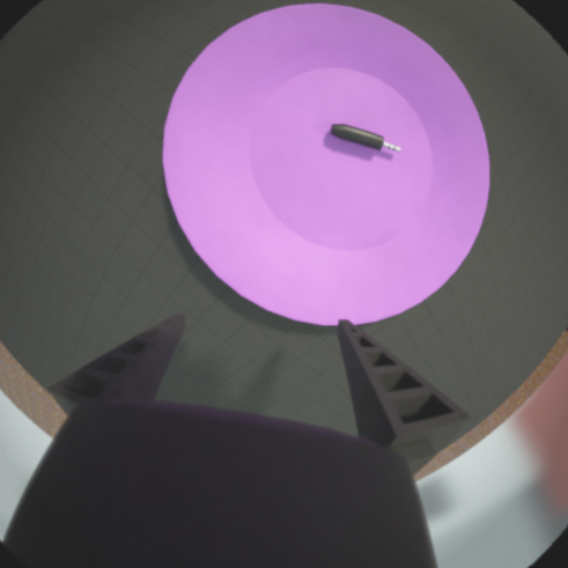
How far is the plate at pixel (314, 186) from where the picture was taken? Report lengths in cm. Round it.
13
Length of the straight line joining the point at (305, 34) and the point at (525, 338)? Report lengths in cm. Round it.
47
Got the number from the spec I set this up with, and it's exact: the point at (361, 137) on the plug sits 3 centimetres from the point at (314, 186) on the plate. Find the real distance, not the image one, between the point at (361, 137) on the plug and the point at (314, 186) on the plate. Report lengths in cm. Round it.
3
